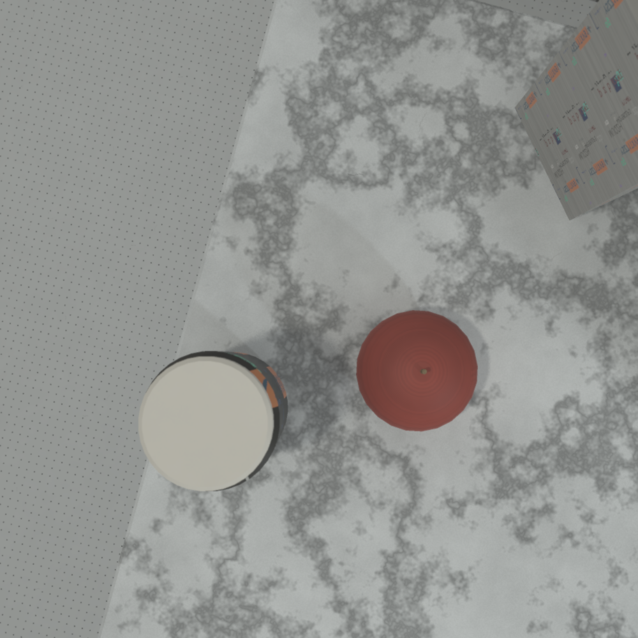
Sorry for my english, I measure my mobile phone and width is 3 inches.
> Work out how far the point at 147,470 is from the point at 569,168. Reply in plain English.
The point at 147,470 and the point at 569,168 are 11.7 inches apart.
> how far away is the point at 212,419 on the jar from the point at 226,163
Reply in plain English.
From the point at 212,419 on the jar to the point at 226,163 it is 34.7 inches.
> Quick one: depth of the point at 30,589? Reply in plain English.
The point at 30,589 is at a depth of 49.2 inches.
